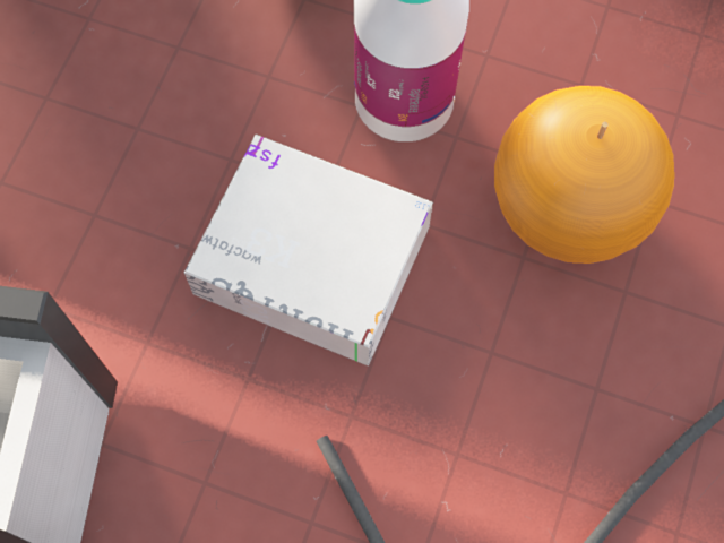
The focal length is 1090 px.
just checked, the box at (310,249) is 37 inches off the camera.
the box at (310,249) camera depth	37 inches
